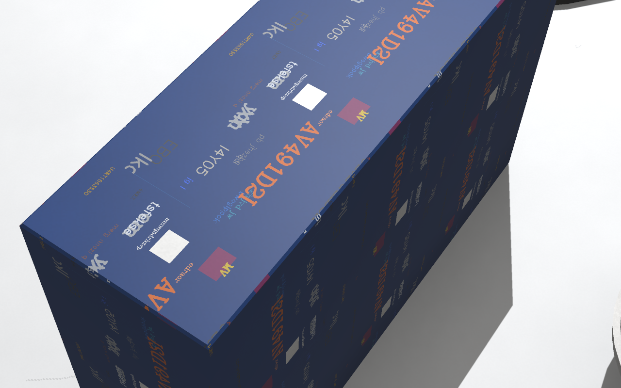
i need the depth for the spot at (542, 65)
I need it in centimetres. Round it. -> 53 centimetres
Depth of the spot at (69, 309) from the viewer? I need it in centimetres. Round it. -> 31 centimetres
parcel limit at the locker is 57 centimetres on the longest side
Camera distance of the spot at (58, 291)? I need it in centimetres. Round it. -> 30 centimetres
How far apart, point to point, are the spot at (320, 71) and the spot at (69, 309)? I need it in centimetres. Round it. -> 11 centimetres
